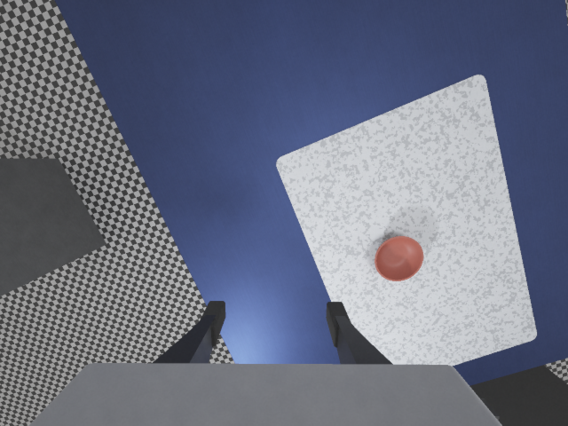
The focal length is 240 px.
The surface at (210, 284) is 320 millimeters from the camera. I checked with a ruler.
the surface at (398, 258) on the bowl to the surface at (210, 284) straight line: 246 millimeters
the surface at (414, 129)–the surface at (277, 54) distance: 173 millimeters
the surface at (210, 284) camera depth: 320 millimeters
